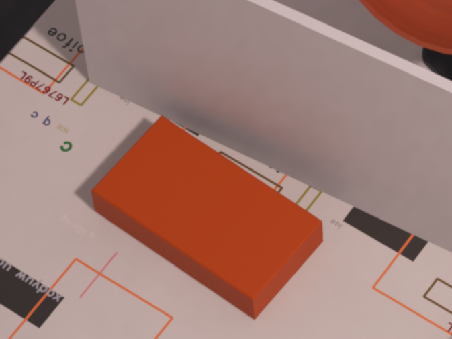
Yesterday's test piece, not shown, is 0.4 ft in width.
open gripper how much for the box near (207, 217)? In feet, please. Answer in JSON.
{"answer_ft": 0.2}
